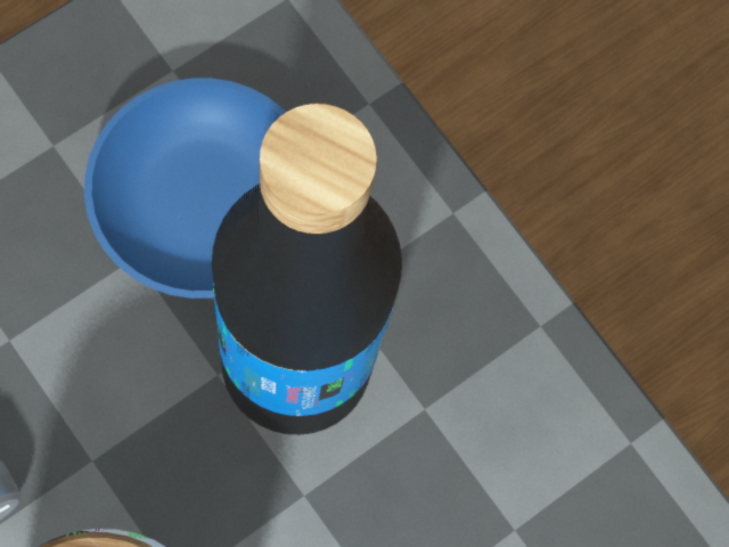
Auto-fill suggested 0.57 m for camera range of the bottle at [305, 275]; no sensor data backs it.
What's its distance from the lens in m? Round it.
0.45 m.
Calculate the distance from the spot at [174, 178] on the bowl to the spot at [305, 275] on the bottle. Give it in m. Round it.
0.2 m.
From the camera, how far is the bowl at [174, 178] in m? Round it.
0.64 m.
